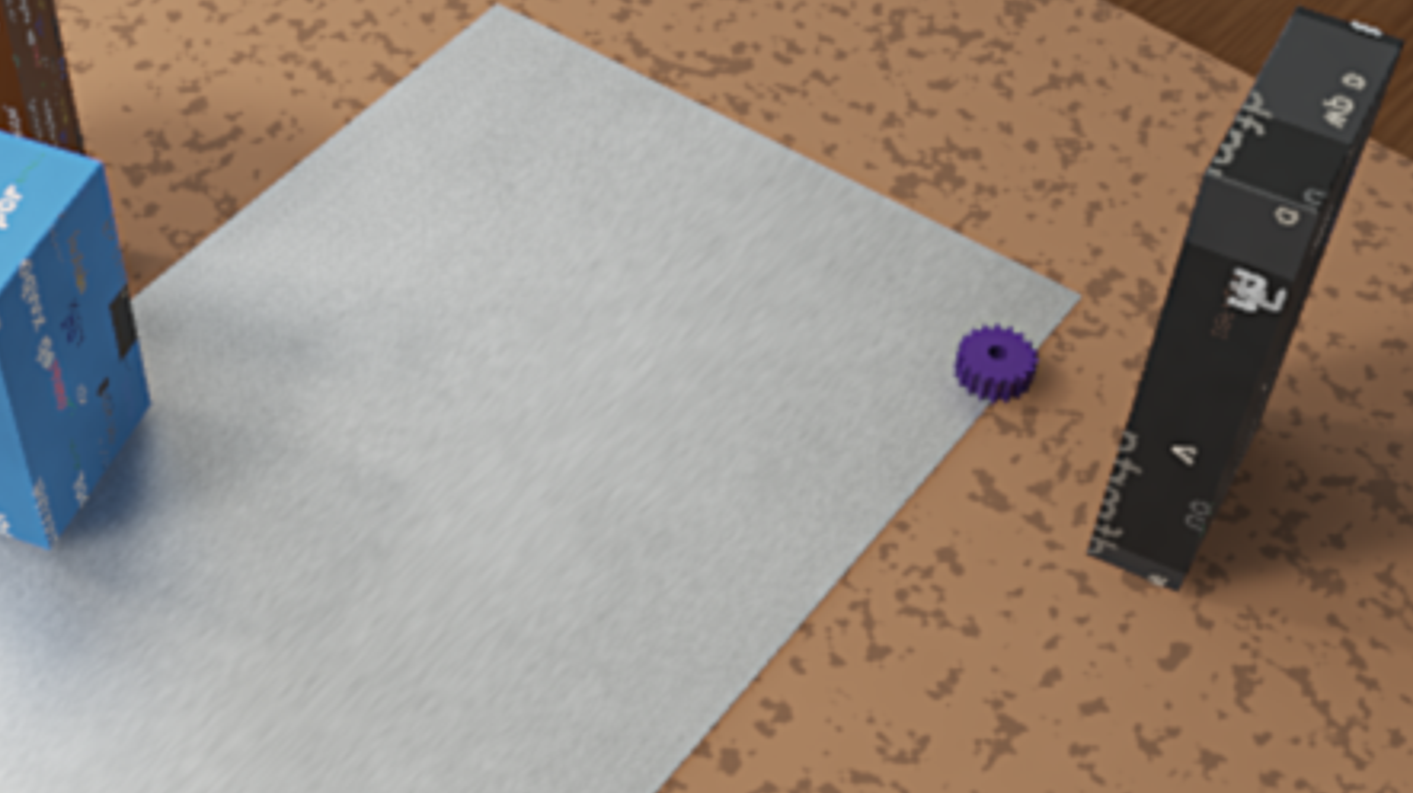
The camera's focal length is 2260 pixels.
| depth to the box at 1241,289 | 0.685 m |
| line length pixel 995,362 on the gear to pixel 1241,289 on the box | 0.166 m |
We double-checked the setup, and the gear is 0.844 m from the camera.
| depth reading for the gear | 0.844 m |
